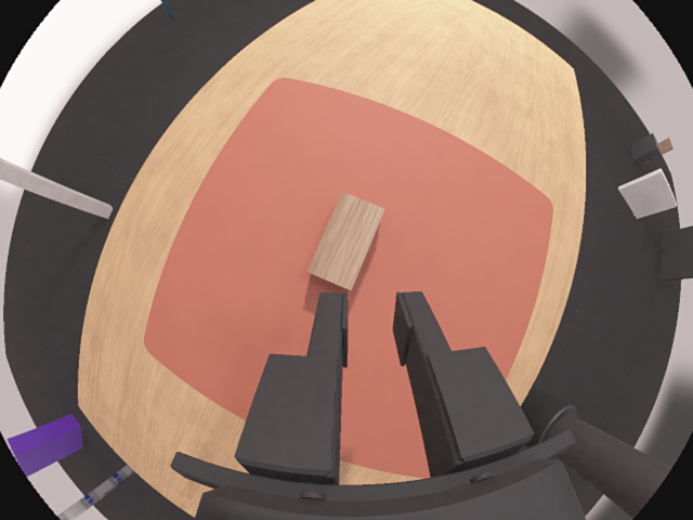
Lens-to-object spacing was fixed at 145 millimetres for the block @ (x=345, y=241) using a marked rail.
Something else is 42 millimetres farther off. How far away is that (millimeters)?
187 millimetres
